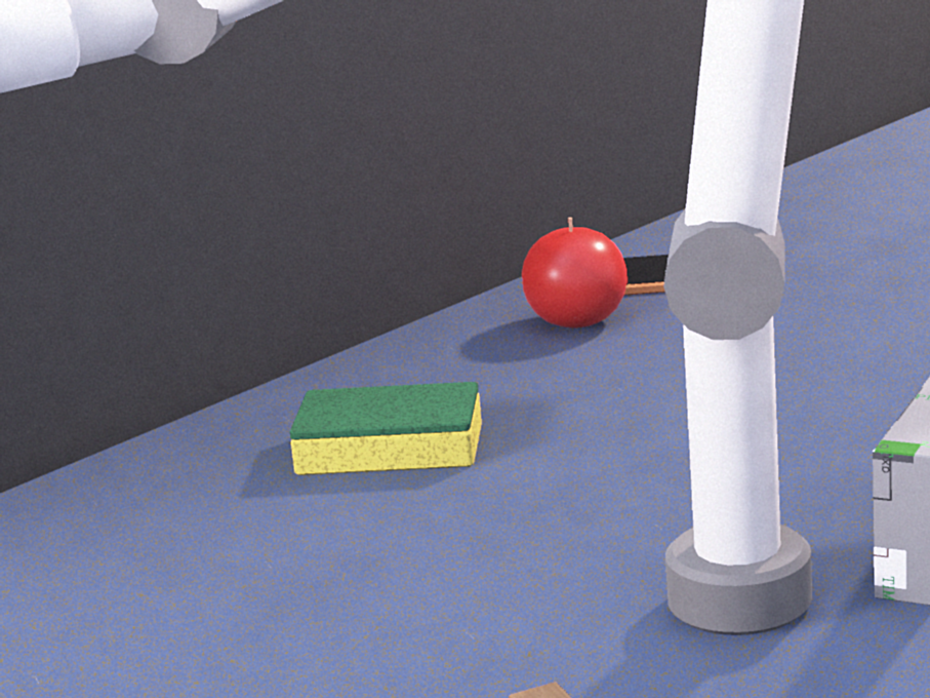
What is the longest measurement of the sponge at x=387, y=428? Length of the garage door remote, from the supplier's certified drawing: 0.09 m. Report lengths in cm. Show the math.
Depth ≈ 132.2 cm
Edge pixels: (290, 433), (480, 423)
Size in pixels = √((480 - 290)² + (433 - 423)²) = 190 px
Focal length ≈ 2080 px
Physical size = depth × size in pixels / focal length = 132.2 × 190 / 2080 = 12.1 cm
